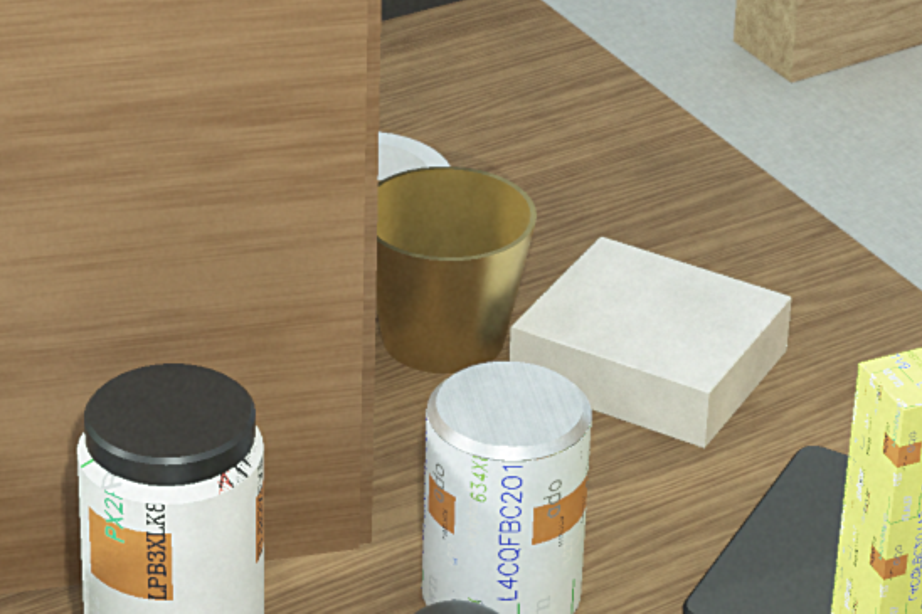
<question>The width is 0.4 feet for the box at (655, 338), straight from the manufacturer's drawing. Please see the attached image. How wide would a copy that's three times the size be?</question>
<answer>1.2 feet</answer>
